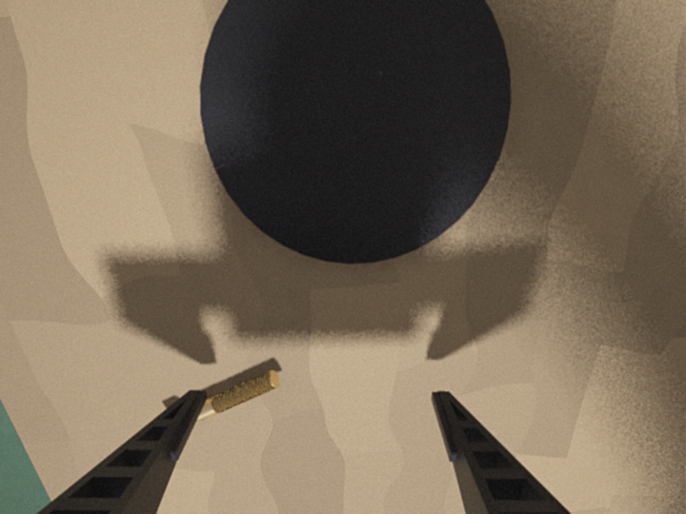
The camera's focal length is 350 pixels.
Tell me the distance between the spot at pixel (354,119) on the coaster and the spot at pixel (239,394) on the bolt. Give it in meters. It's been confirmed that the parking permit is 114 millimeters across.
0.118 m

